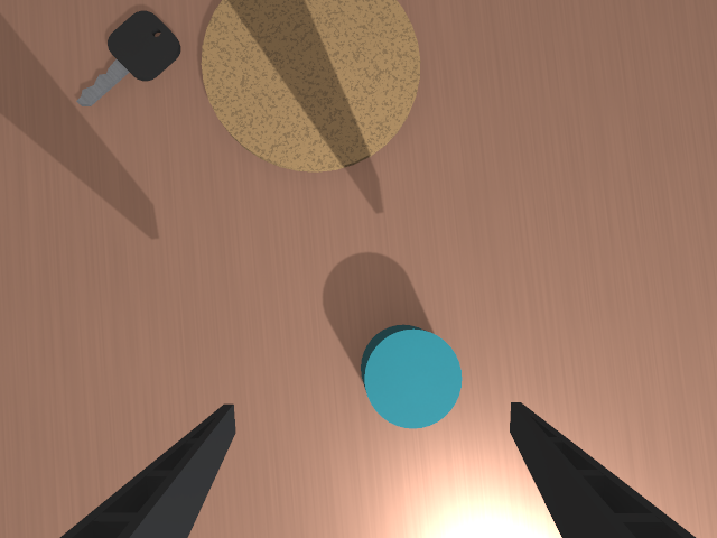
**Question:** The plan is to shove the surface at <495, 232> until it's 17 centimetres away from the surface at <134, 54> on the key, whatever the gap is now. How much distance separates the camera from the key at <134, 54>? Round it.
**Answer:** The camera is 20 centimetres from the key at <134, 54>.

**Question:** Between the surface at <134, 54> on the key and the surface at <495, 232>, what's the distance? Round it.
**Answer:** I'd say 19 centimetres.

